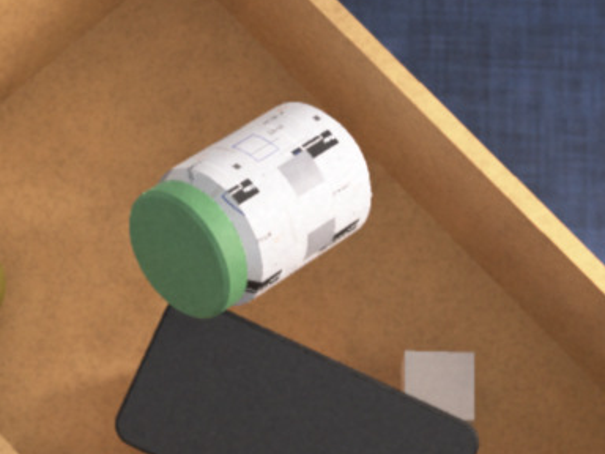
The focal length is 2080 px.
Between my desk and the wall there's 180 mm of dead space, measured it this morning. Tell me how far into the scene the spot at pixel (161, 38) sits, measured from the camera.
Roughly 1098 mm.
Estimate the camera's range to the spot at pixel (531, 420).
I'd estimate 1039 mm.
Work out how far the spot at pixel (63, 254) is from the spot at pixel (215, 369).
Roughly 148 mm.
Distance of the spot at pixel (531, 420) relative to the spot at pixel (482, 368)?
Close to 35 mm.
